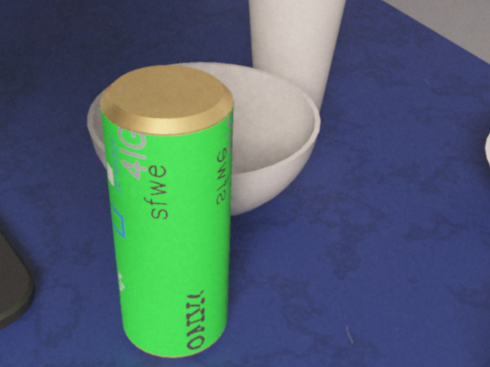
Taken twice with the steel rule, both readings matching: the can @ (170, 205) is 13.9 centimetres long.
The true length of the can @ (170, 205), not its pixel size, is 13.9 centimetres.
